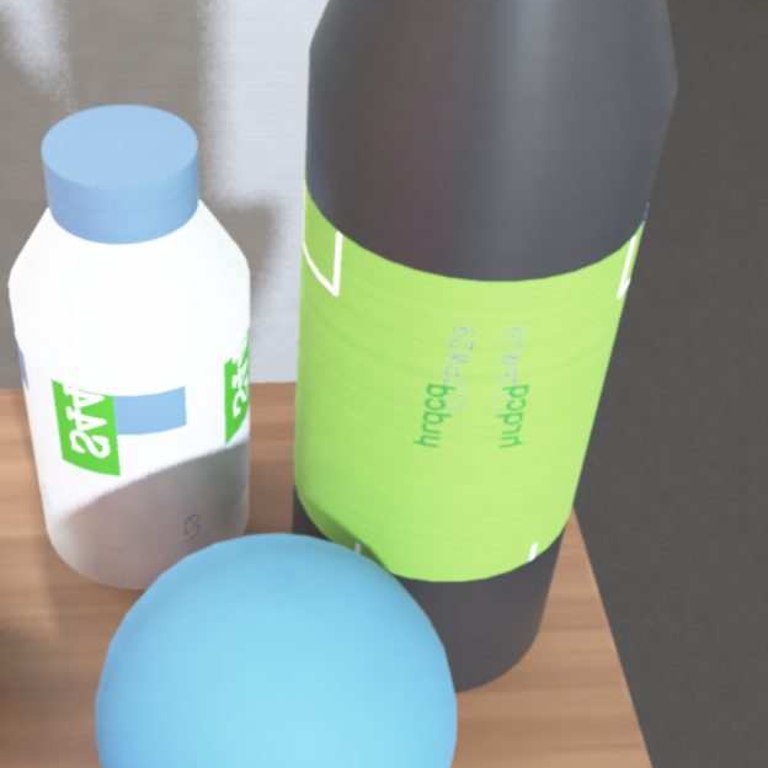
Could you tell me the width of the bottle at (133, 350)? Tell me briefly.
Just about 4.8 centimetres.
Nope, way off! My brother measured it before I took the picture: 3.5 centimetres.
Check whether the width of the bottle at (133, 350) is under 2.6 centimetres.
no
